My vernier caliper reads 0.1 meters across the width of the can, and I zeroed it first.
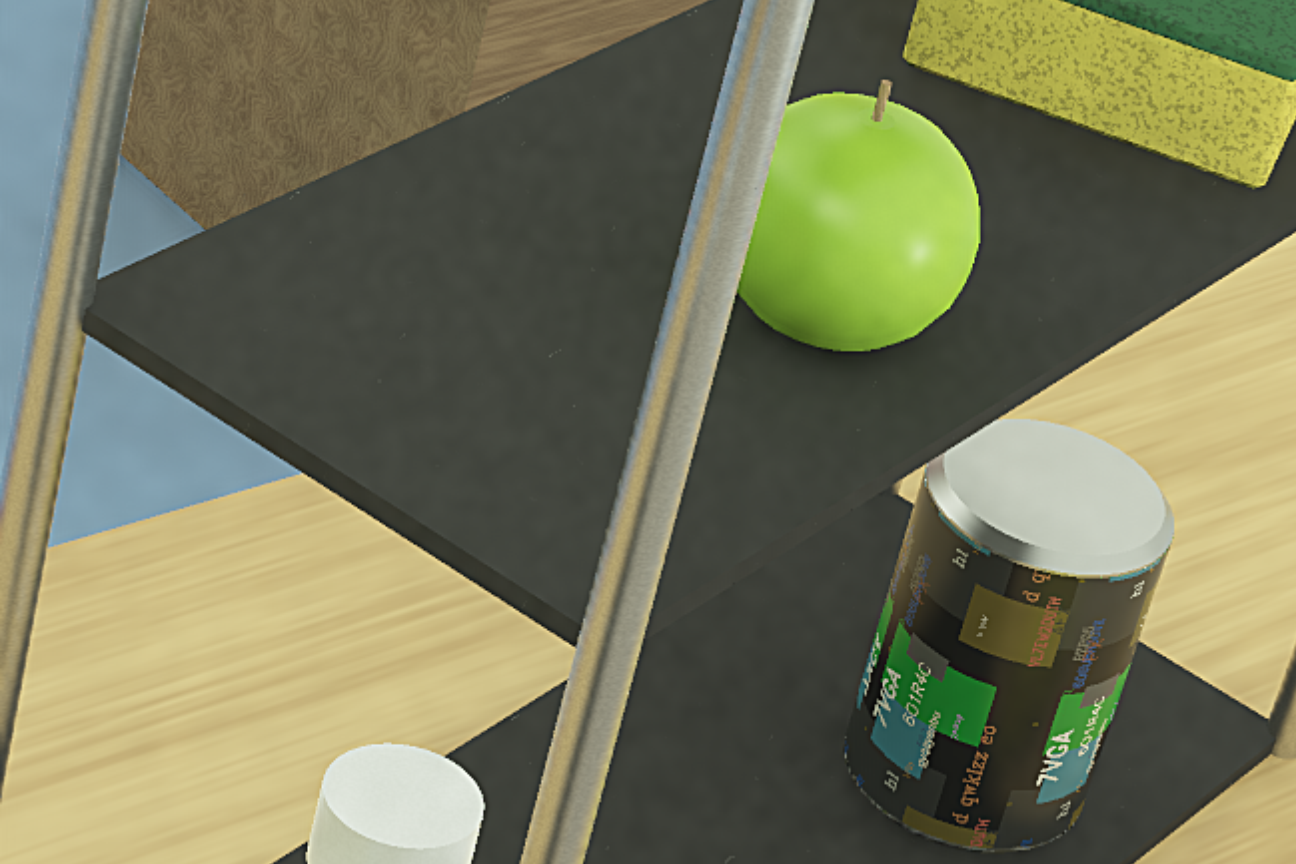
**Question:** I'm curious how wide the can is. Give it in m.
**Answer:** 0.1

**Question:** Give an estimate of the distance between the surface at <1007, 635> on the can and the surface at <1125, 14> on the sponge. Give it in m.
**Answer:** 0.27

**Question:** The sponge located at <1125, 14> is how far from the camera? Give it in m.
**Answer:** 1.7

